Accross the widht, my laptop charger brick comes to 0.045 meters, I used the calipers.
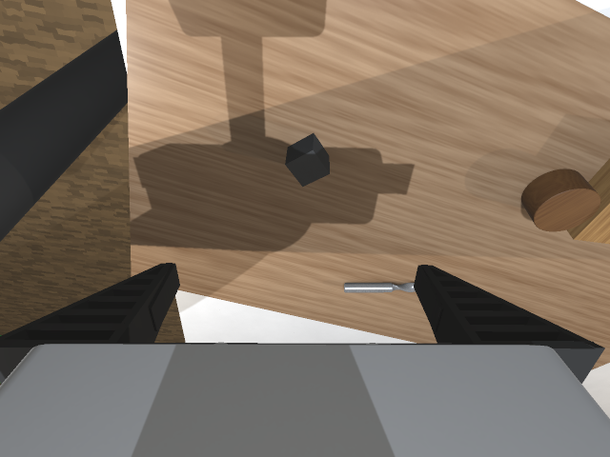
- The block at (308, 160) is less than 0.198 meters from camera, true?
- No
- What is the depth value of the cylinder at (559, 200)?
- 0.265 meters
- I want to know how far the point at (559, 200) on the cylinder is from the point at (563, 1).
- 0.138 meters
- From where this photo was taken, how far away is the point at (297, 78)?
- 0.233 meters
